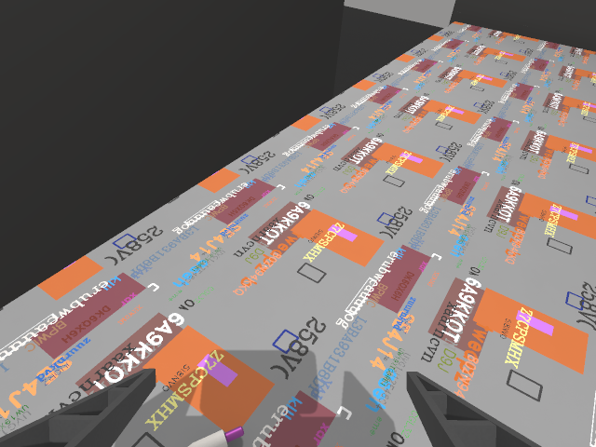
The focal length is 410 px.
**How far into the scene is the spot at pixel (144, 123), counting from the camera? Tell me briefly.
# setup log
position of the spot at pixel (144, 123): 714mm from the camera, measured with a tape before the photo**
That's 714mm.

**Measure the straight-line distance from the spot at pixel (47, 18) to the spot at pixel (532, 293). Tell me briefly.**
I get 622mm.

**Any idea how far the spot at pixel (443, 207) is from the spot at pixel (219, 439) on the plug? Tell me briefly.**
I get 296mm.

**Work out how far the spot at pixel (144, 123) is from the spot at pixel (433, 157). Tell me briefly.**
I get 492mm.

